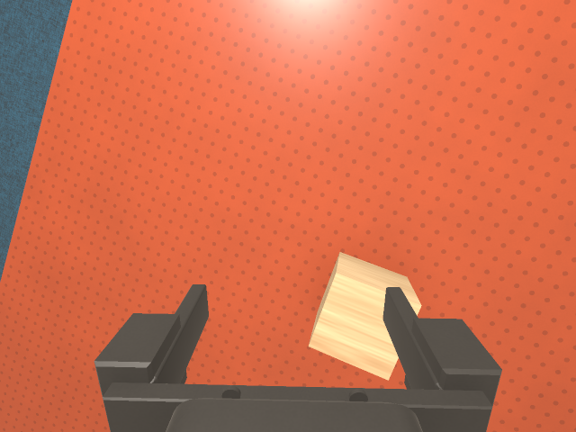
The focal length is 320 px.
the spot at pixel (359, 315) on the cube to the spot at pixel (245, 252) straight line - 11 cm
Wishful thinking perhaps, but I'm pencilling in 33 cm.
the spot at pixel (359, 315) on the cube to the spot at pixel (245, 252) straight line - 11 cm
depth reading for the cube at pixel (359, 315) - 19 cm
